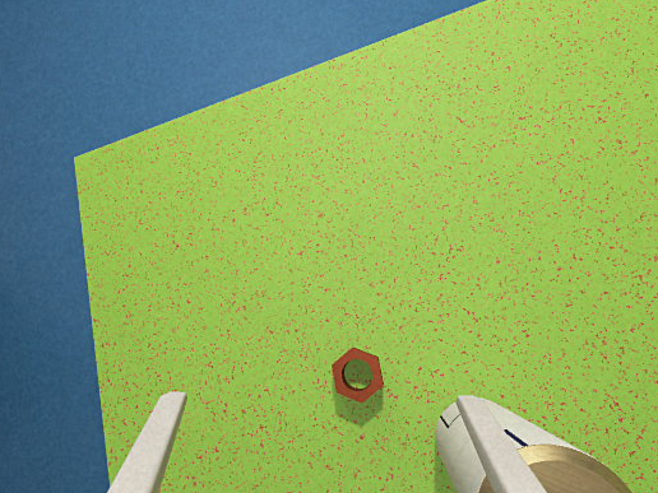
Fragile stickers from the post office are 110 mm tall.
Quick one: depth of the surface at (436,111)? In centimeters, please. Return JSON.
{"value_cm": 31.7}
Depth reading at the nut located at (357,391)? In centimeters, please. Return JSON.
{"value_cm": 25.7}
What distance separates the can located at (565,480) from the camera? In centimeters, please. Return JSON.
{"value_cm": 13}
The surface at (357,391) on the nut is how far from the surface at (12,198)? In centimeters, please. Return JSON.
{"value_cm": 160.4}
